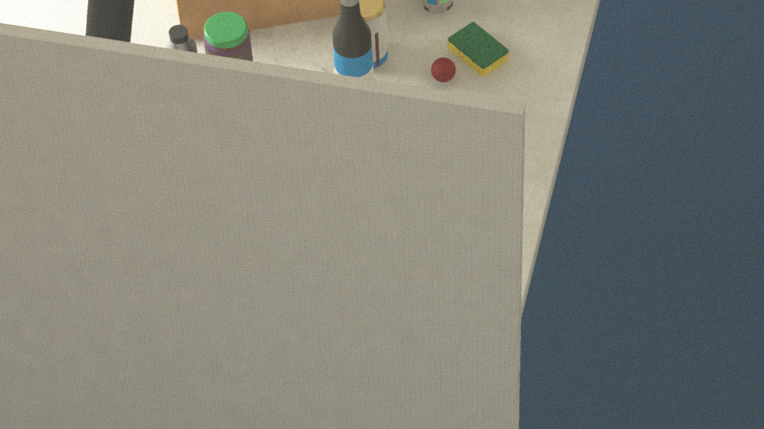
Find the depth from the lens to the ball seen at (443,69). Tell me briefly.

Maybe 367 cm.

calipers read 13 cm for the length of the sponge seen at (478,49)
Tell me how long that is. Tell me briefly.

No need to estimate: it's 13 cm.

